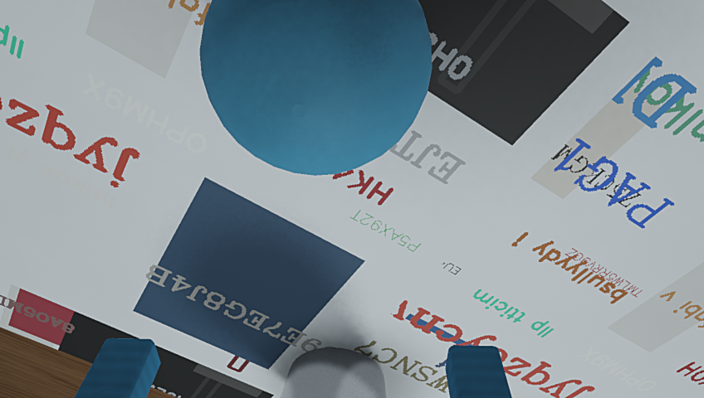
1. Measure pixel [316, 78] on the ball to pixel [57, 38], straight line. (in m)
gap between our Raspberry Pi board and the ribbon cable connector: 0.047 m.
0.125 m.
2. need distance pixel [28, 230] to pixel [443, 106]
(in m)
0.205 m.
